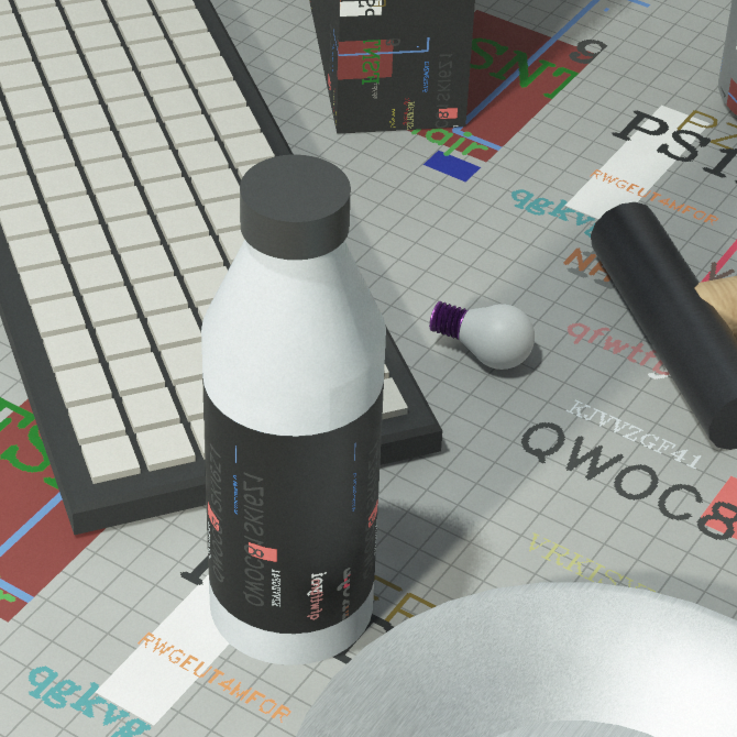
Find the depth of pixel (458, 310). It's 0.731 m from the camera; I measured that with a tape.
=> The range from the camera to pixel (458, 310) is 0.731 m.
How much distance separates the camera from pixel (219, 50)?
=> Pixel (219, 50) is at a depth of 0.851 m.
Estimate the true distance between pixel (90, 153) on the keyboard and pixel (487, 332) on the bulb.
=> Taking depth into account, pixel (90, 153) on the keyboard and pixel (487, 332) on the bulb are 0.177 m apart.
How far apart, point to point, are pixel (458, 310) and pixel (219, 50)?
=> From pixel (458, 310) to pixel (219, 50) it is 0.186 m.
